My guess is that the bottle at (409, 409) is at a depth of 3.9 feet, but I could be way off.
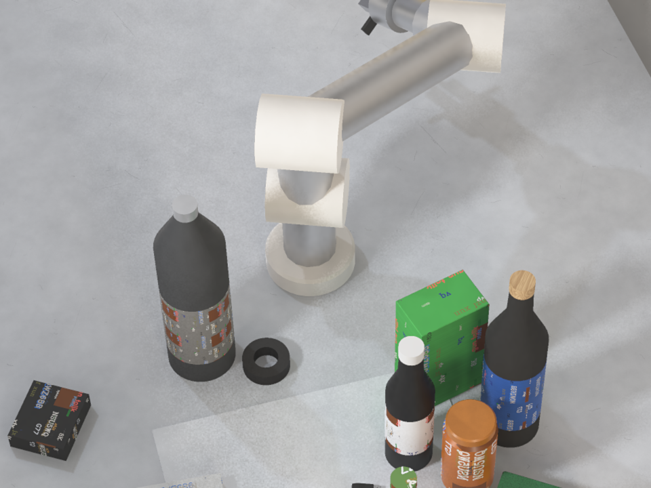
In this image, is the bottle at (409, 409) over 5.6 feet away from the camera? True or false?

True

